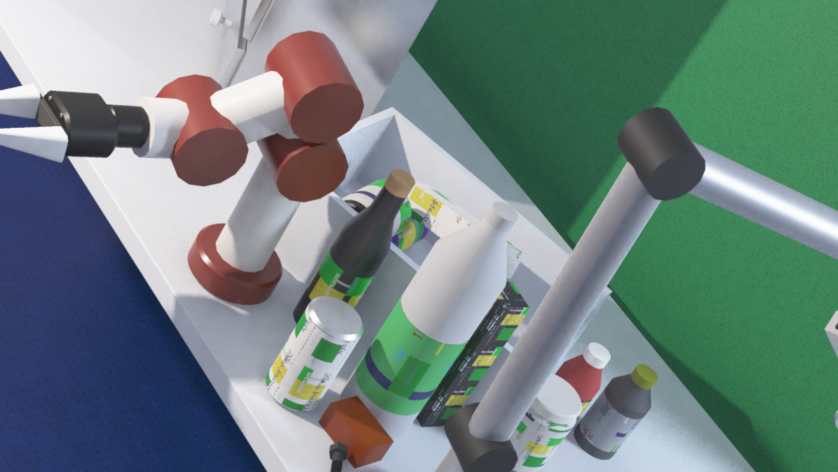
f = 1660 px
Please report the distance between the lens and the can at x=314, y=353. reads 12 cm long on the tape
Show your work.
True size = 12.0 cm (your figure)
Endpoints: (283, 405), (345, 302)
Size in pixels = √((345 − 283)² + (405 − 302)²) = 120 px
Distance = focal length × true size ÷ size in pixels = 1660 × 12.0 ÷ 120 = 166.0 cm
